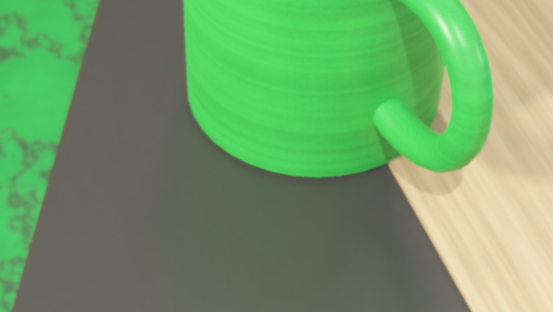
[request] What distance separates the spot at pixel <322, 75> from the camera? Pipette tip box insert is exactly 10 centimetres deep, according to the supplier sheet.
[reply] Looks like 34 centimetres.
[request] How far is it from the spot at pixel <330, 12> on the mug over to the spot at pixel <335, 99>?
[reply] My estimate is 2.9 centimetres.
